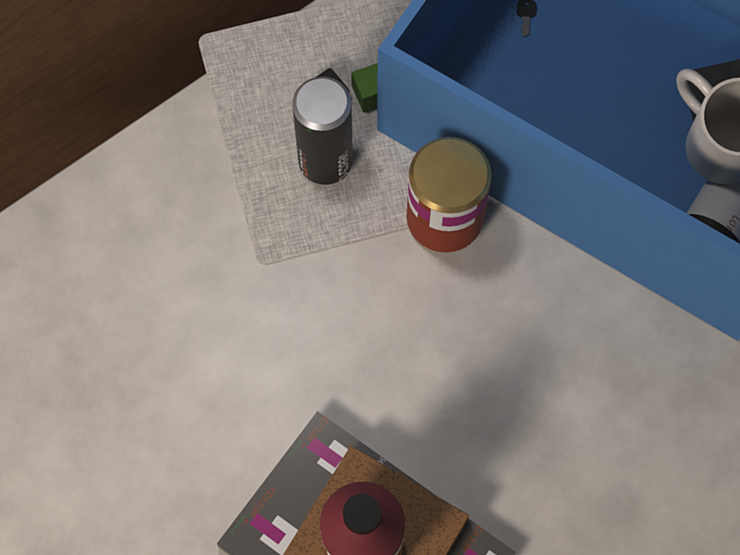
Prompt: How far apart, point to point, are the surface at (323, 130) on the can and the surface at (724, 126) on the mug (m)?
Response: 0.38 m

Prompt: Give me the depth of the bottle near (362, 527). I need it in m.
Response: 1.21 m

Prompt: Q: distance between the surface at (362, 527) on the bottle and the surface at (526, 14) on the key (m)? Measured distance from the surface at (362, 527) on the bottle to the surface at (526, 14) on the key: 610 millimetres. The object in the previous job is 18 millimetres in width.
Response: 0.61 m

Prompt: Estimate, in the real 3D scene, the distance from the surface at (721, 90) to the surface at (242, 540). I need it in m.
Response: 0.59 m

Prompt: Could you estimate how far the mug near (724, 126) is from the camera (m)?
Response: 1.47 m

